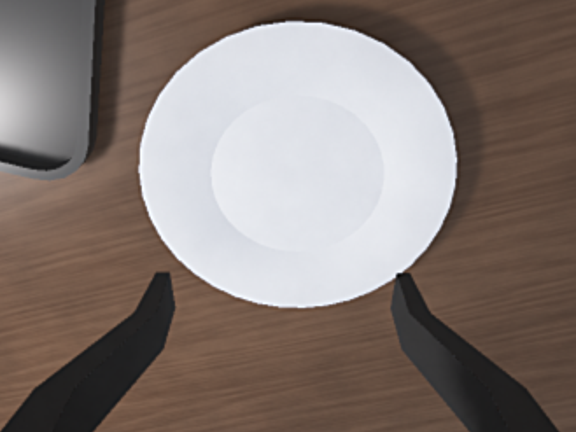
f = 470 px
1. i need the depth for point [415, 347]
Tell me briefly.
Approximately 13.8cm.
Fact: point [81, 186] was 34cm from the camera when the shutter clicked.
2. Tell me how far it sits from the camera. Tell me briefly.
34cm from the camera.
